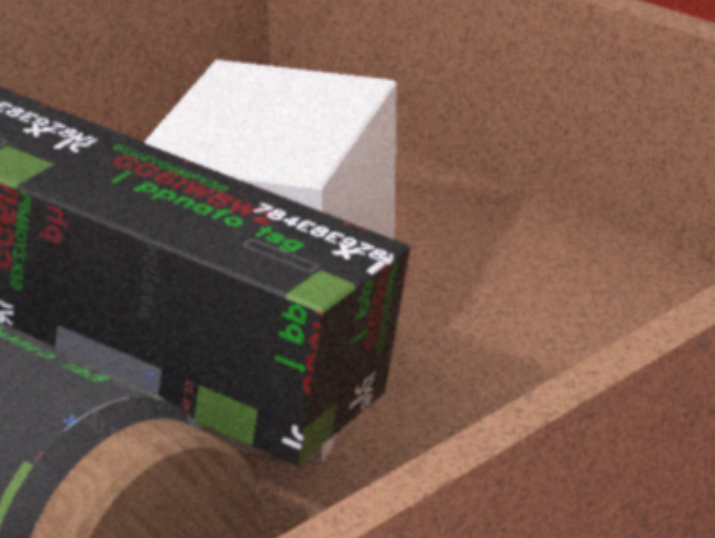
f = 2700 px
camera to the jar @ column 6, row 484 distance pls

around 58.8cm

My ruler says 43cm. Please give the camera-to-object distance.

43cm

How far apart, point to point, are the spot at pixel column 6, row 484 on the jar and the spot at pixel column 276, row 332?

around 5.6cm

